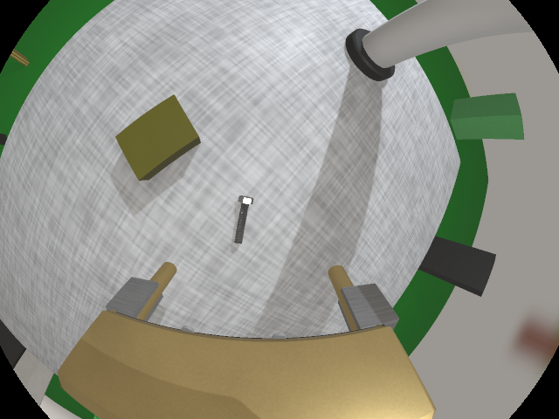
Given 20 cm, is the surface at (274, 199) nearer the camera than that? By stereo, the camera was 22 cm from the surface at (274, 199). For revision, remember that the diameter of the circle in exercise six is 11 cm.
no
